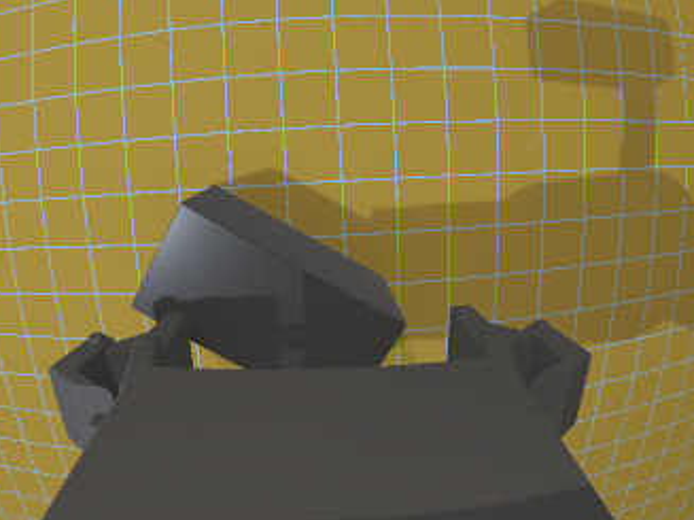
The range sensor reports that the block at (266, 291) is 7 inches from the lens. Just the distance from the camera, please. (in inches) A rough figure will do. 7
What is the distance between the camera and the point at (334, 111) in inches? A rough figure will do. 9
